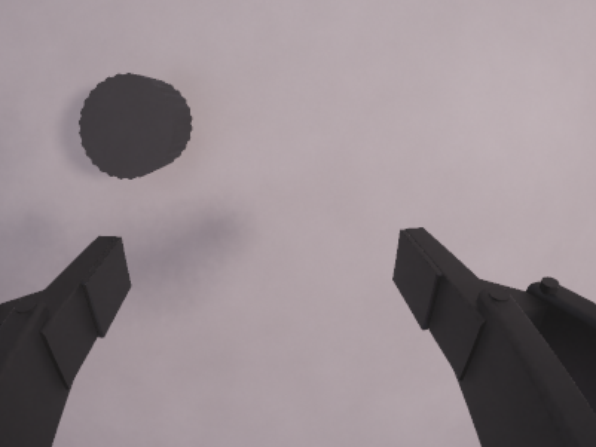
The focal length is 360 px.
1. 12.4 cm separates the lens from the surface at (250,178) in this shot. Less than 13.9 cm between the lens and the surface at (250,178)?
Yes
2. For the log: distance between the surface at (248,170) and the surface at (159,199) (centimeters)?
3.5 cm
